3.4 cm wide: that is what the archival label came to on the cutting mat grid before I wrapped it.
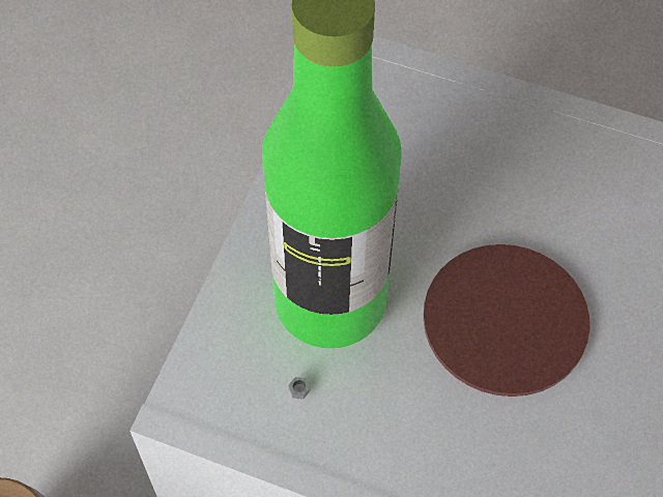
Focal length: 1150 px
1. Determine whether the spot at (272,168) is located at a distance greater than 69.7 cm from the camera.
no
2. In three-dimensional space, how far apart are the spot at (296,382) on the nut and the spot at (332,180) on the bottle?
15.3 cm
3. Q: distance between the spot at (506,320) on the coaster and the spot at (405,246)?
6.9 cm
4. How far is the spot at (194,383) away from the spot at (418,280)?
13.2 cm
